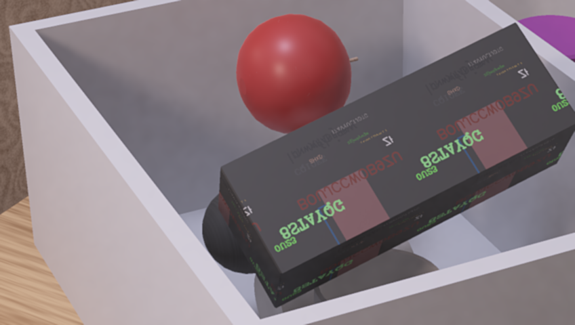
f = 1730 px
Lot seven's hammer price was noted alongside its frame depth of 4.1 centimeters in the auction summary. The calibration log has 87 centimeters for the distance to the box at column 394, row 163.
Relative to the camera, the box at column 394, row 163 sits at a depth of 87 centimeters.
